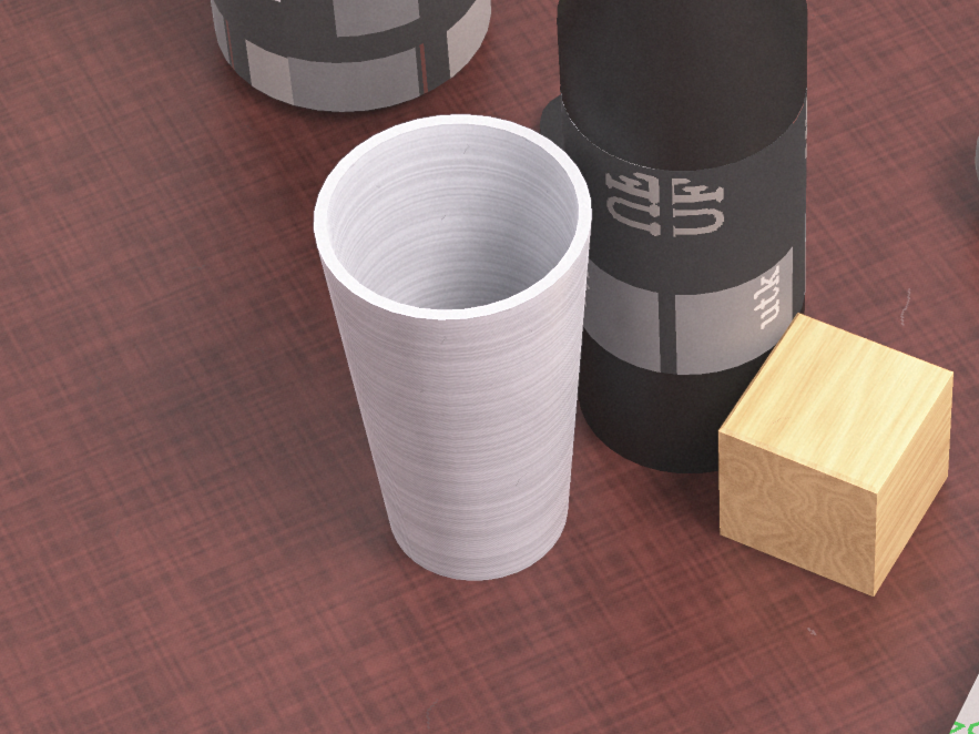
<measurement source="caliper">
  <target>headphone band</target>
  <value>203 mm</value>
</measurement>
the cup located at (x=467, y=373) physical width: 58 mm
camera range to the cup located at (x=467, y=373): 945 mm
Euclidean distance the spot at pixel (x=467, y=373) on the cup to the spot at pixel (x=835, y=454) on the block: 100 mm
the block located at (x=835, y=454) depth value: 988 mm
